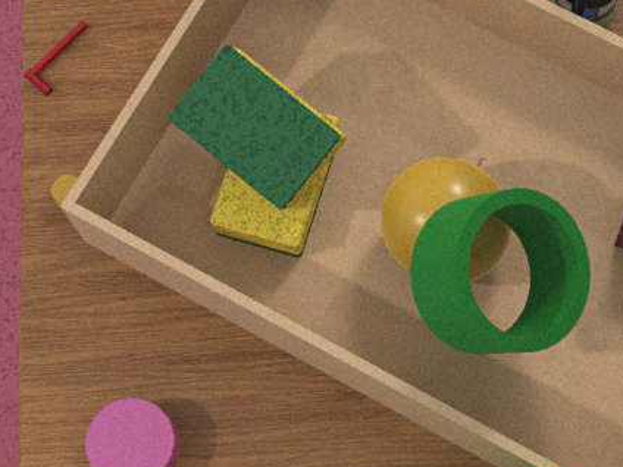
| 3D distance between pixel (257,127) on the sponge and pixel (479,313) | 186 mm |
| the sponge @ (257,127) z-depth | 955 mm |
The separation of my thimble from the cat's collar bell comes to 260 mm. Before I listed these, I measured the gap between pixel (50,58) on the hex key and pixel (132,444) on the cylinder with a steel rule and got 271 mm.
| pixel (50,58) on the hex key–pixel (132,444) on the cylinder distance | 271 mm |
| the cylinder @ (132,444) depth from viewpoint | 964 mm |
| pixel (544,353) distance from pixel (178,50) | 297 mm |
